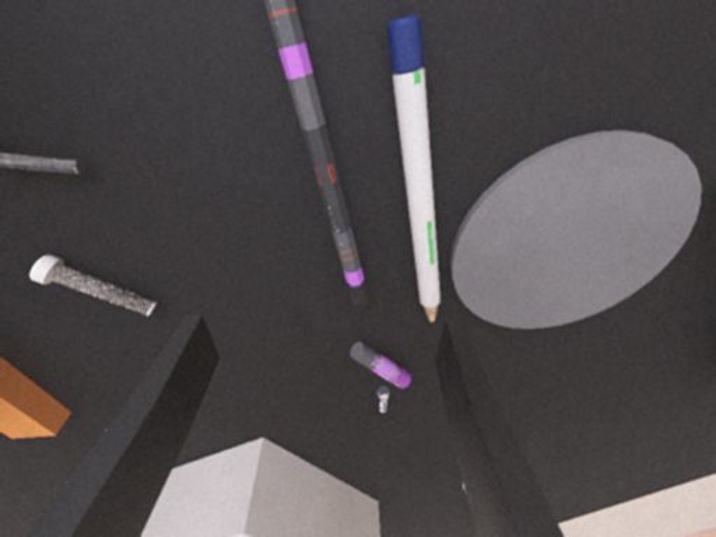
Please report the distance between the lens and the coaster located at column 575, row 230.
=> Roughly 5.4 inches from the viewpoint.
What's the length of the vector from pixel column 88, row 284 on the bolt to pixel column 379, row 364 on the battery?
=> It's about 5.8 inches.
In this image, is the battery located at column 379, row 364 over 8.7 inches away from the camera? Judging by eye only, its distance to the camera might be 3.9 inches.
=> no
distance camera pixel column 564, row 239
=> I'd say 5.5 inches.
